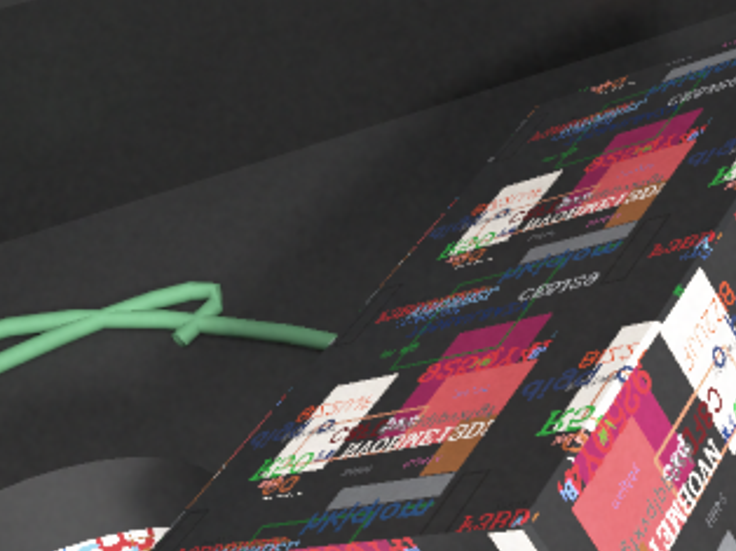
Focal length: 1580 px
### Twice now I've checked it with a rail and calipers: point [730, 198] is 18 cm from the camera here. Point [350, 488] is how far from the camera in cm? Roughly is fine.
about 17 cm

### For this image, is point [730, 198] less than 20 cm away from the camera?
yes

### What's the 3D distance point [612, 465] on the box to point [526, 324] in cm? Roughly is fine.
about 3 cm

